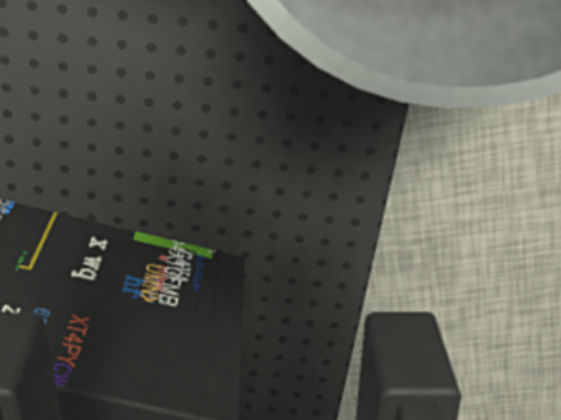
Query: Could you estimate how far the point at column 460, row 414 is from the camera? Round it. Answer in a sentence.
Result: The distance between the lens and the point at column 460, row 414 is 28 cm.
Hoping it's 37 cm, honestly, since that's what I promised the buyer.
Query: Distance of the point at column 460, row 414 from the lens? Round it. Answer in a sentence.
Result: The camera is separated from the point at column 460, row 414 by 28 cm.
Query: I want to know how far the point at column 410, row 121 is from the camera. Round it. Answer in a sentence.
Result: Relative to the camera, the point at column 410, row 121 sits at a depth of 22 cm.
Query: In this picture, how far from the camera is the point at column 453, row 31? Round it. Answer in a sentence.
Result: The z-distance from the camera to the point at column 453, row 31 is 12 cm.
